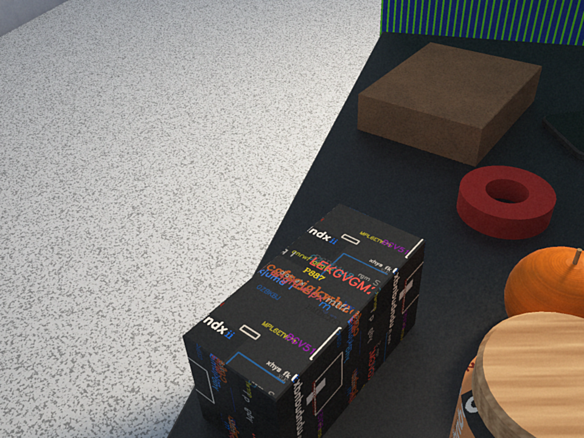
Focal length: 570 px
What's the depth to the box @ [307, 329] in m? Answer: approx. 0.269 metres
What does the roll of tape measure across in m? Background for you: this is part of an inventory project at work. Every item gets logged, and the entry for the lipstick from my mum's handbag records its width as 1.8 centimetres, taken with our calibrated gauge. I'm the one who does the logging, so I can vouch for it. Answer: approx. 0.067 metres
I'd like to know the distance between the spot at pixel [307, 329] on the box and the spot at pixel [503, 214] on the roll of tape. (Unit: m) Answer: approx. 0.212 metres
